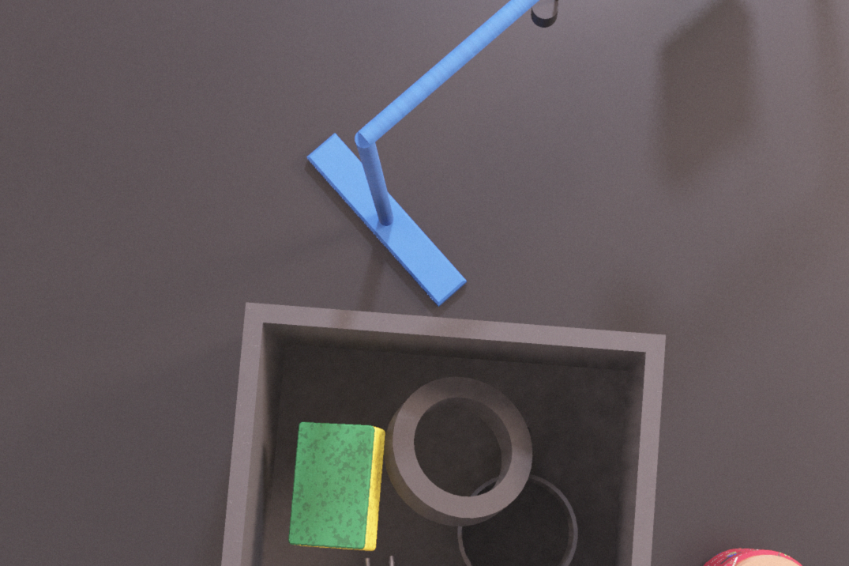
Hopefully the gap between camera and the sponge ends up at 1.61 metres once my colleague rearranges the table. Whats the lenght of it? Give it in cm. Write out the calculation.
Distance from the camera ≈ 140.7 cm
Edges: (331, 547), (342, 424)
Size in pixels = √((342 - 331)² + (547 - 424)²) = 123 px
Focal length ≈ 1940 px
True size = distance from the camera · size in pixels / focal length = 140.7 · 123 / 1940 = 8.9 cm
